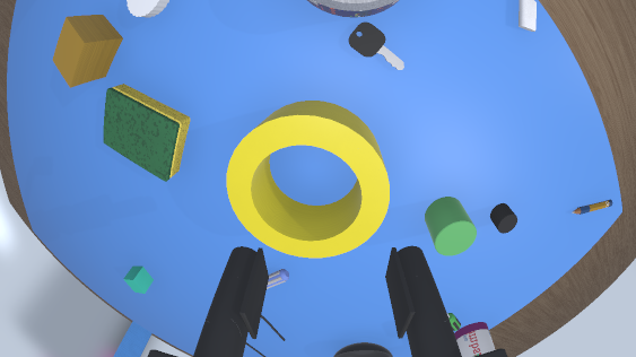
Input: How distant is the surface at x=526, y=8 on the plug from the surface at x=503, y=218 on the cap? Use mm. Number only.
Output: 188
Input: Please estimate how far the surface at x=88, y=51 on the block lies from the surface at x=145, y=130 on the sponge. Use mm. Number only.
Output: 97
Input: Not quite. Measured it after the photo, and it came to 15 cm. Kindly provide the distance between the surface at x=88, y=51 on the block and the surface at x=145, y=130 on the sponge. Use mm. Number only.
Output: 150
